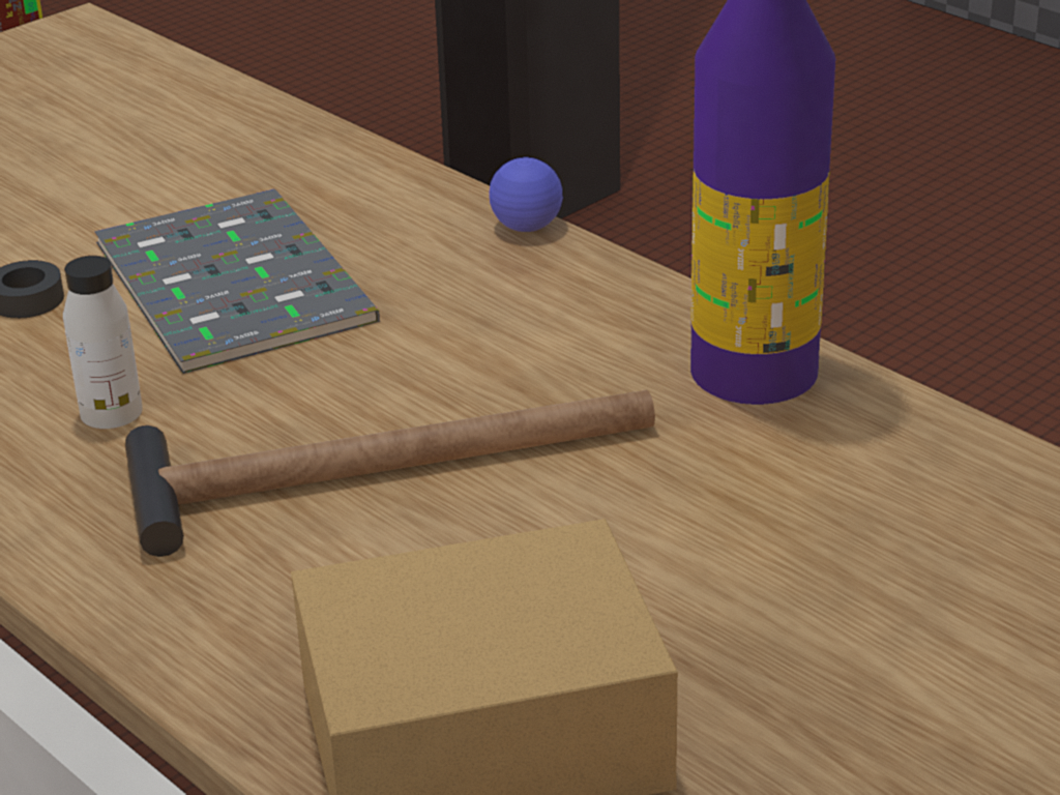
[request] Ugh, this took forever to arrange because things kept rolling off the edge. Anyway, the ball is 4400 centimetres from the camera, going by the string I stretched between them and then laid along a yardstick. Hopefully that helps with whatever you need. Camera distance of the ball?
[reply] It looks closer to 157.2 centimetres, so I'd double-check that 4400 centimetres.
